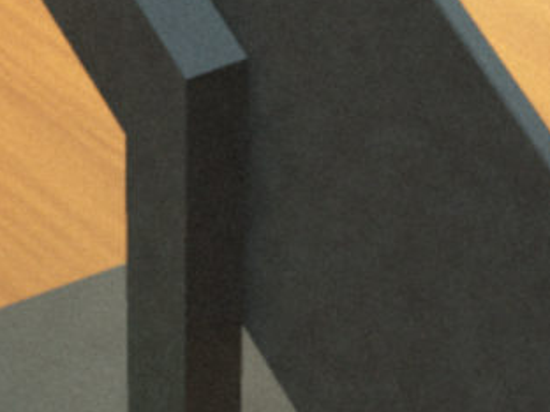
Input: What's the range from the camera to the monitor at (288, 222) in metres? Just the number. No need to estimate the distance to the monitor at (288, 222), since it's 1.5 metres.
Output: 1.5
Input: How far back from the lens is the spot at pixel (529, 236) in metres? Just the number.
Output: 1.32
